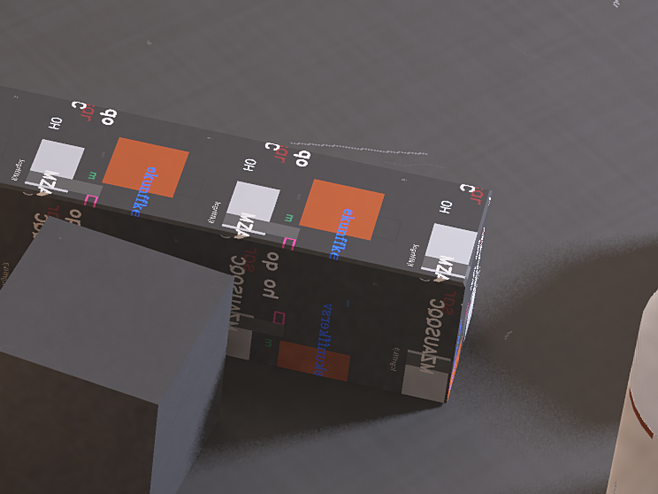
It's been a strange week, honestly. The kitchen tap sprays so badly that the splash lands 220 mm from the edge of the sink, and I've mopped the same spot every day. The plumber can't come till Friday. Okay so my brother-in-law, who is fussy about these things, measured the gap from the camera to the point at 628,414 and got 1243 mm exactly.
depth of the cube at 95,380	1297 mm
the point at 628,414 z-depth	1243 mm
